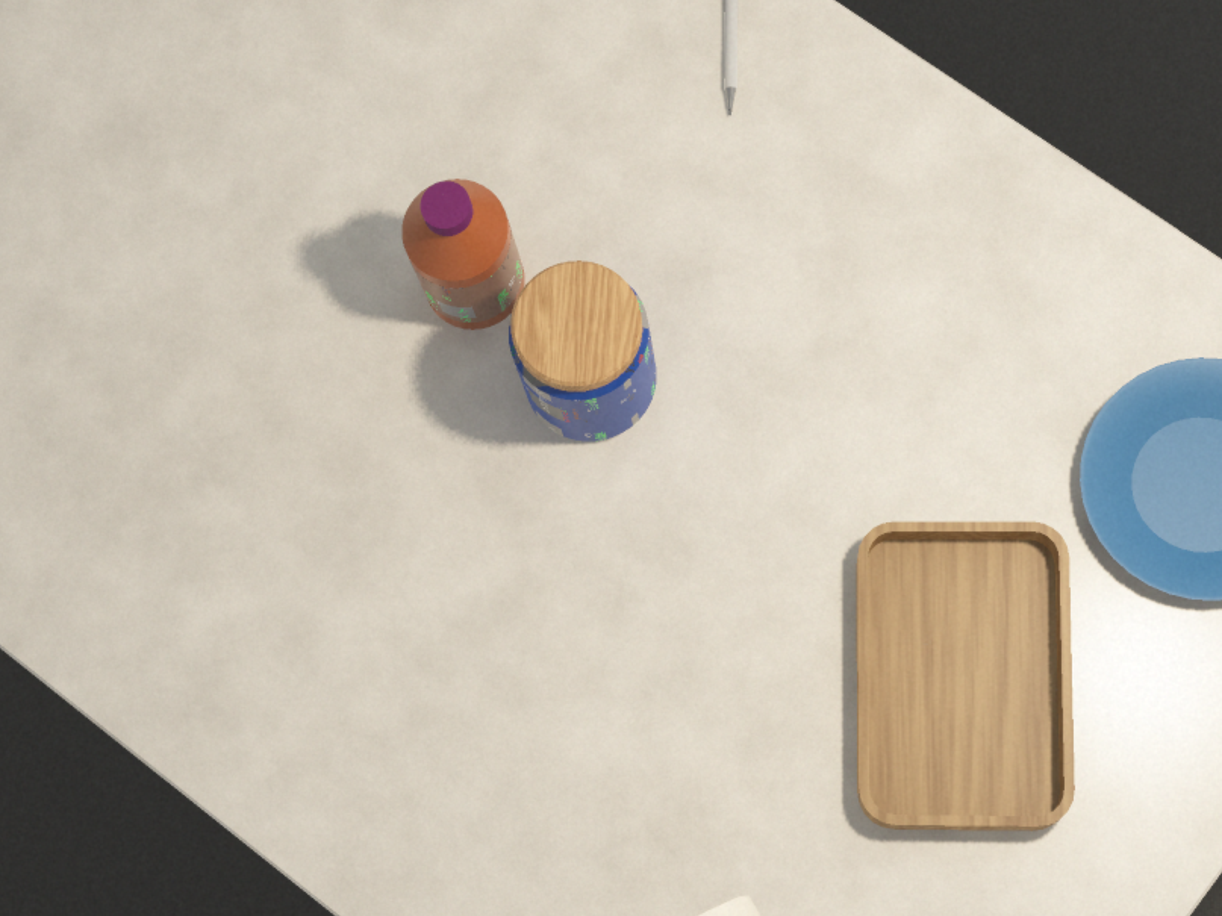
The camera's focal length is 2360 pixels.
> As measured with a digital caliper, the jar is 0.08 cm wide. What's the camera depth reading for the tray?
1.45 m
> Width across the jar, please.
It looks closer to 0.08 m, so I'd double-check that 0.08 cm.
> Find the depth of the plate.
1.46 m
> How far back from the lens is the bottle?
1.42 m
